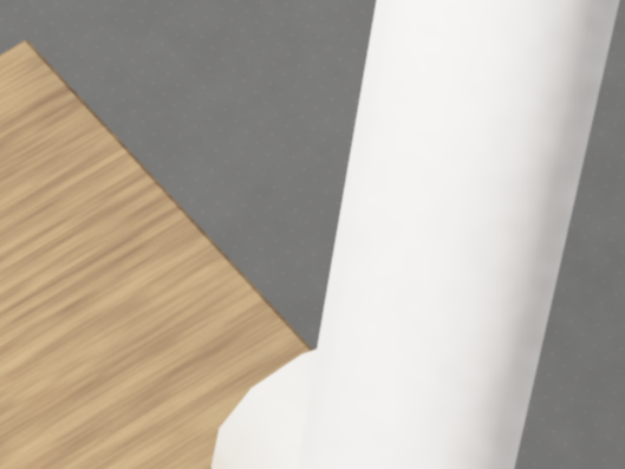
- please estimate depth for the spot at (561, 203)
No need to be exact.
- around 123 centimetres
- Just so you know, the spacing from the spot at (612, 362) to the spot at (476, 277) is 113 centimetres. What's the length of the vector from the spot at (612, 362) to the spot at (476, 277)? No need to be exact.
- 113 centimetres
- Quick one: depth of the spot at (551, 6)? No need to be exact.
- around 115 centimetres
